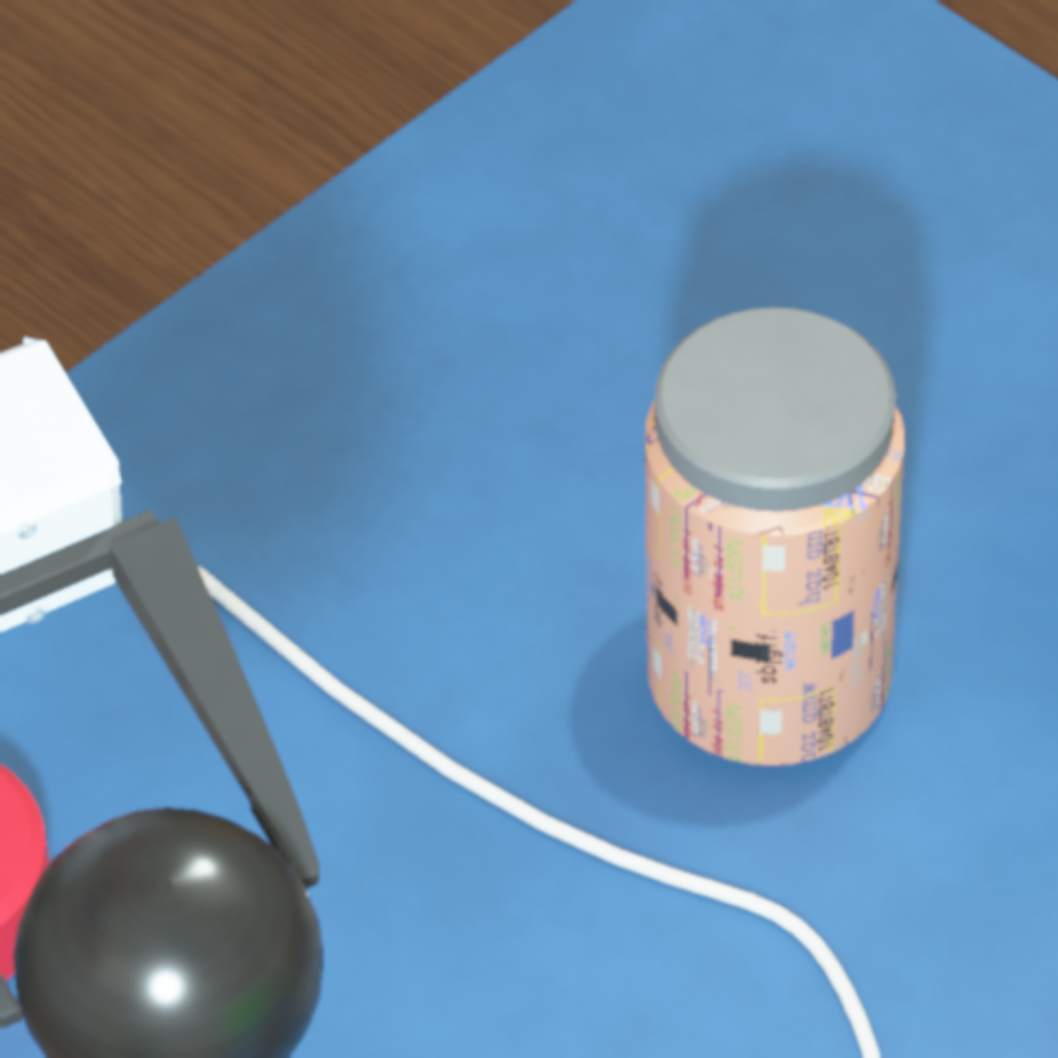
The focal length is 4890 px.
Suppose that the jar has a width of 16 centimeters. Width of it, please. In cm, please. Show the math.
Physical size = 16.0 cm (as stated)
So the width is 16.0 cm.
